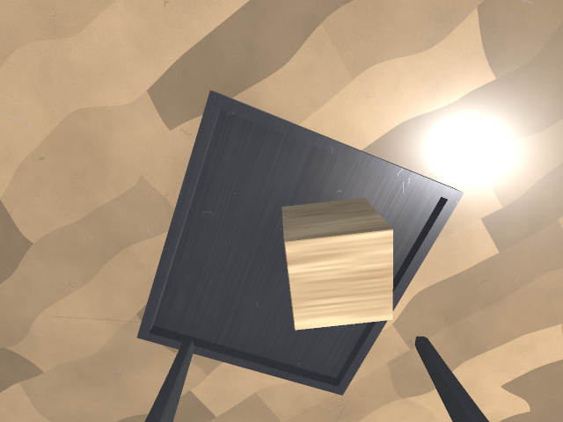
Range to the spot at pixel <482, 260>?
about 21.3 centimeters
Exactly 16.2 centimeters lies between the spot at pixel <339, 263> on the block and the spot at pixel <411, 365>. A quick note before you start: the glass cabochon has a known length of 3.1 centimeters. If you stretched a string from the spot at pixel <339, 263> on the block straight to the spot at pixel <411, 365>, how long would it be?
16.2 centimeters
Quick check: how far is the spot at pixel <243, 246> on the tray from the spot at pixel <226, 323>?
about 6.7 centimeters
